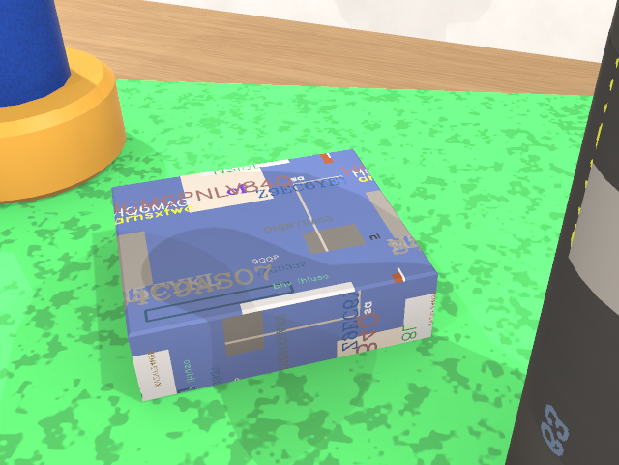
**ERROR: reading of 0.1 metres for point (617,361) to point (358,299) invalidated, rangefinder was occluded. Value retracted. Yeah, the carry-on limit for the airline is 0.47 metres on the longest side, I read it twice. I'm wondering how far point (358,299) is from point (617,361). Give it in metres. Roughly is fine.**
0.09

